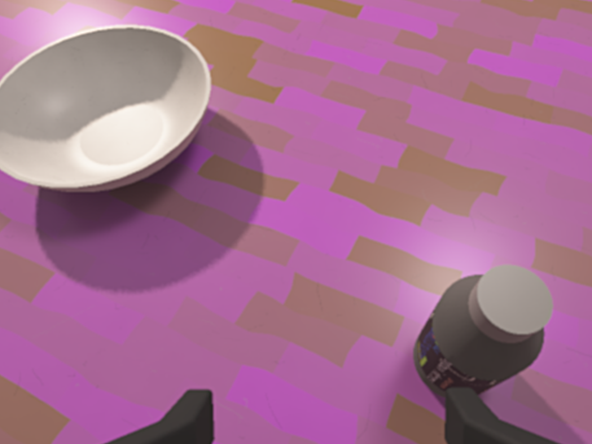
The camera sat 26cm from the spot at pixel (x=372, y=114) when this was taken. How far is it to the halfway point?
13cm
